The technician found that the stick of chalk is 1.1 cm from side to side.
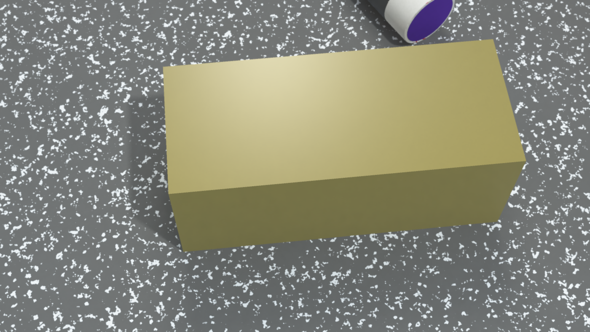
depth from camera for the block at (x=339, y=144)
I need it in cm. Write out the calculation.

Real size ~ 6.6 cm
Edge pixels: (336, 52), (352, 235)
Size in pixels = sqrt((352 - 336)**2 + (235 - 52)**2) = 184 px
Focal length ~ 880 px
Distance = focal length * real size / size in pixels = 880 * 6.6 / 184 = 31.6 cm
